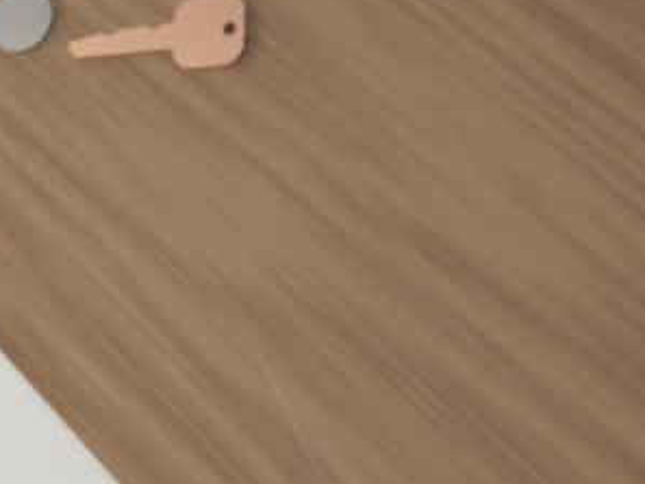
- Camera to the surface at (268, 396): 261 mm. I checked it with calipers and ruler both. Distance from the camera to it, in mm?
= 261
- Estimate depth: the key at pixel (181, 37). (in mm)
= 288
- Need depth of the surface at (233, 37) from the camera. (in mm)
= 284
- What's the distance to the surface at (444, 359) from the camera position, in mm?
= 252
